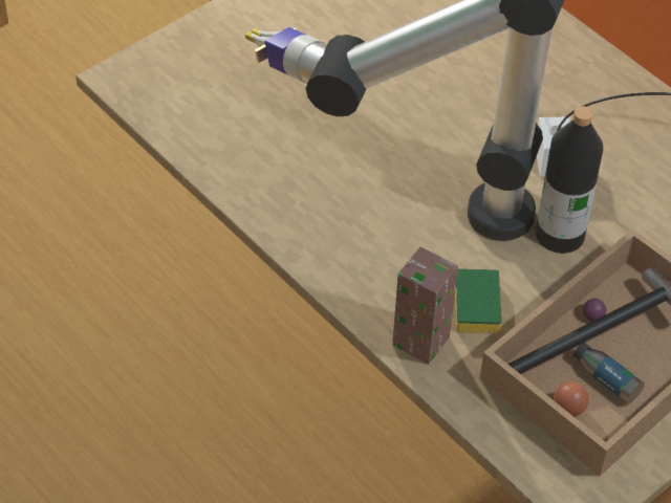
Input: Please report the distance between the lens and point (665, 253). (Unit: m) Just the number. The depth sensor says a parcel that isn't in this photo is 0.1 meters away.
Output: 2.93
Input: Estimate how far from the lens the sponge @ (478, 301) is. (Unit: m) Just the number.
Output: 2.91
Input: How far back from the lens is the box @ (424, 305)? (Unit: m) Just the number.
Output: 2.76
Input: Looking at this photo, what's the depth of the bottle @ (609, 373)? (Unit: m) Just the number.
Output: 2.81
